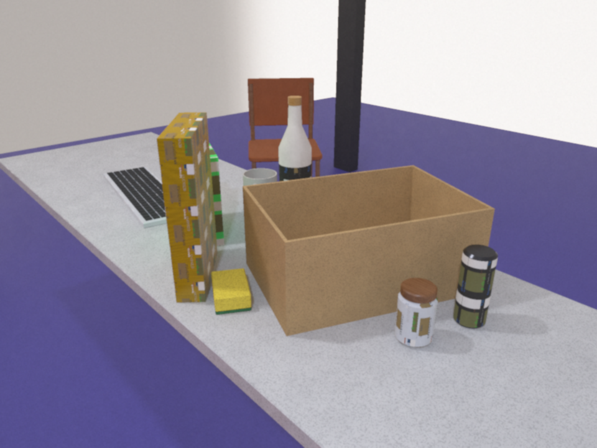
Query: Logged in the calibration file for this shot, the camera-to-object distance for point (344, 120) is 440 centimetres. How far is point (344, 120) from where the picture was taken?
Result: Point (344, 120) has a depth from the camera of 440 centimetres.
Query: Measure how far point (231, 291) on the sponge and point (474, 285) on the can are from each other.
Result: Point (231, 291) on the sponge and point (474, 285) on the can are 44.8 centimetres apart.
